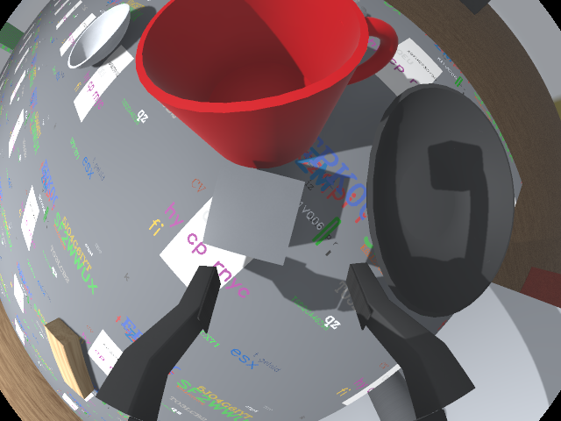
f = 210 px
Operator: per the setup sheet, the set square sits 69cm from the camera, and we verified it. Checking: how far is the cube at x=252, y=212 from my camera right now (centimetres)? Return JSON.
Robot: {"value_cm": 9.1}
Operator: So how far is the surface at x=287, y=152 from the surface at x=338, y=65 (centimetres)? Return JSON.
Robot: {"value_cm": 5.1}
